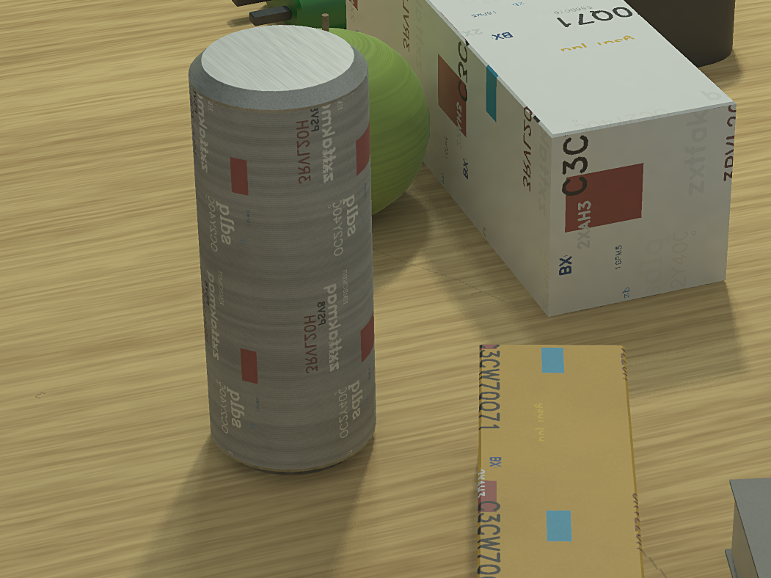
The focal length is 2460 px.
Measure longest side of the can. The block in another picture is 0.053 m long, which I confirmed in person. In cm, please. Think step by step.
Distance ~ 75.2 cm
Opposite edges: (277, 25), (287, 474)
Apparent size = sqrt((287 - 277)**2 + (474 - 25)**2) = 449 px
Real size = distance * apparent size / focal length = 75.2 * 449 / 2460 = 13.7 cm
